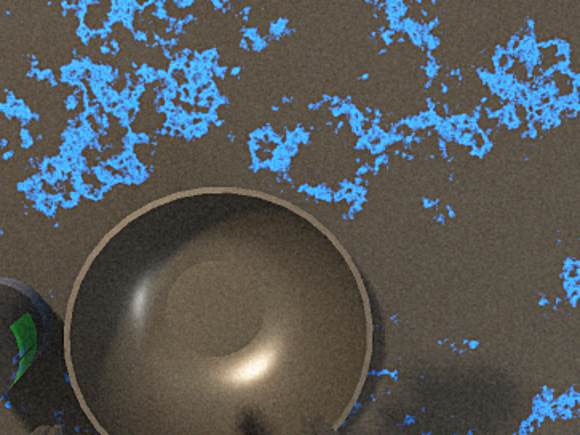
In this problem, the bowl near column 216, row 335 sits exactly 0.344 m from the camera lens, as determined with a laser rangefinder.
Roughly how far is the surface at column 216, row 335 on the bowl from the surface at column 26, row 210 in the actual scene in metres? About 0.173 m
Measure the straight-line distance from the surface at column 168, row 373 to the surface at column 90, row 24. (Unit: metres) About 0.263 m
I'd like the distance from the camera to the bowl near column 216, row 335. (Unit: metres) 0.344 m
